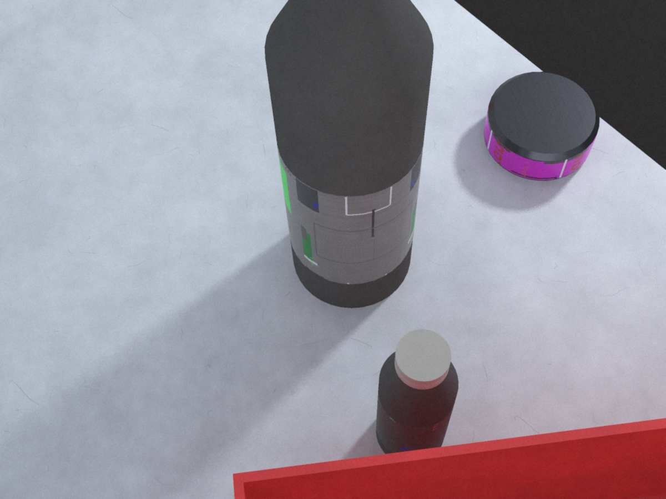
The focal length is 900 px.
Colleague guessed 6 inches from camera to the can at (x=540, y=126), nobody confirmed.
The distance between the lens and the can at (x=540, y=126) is 27 inches.
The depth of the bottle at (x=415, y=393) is 19 inches.
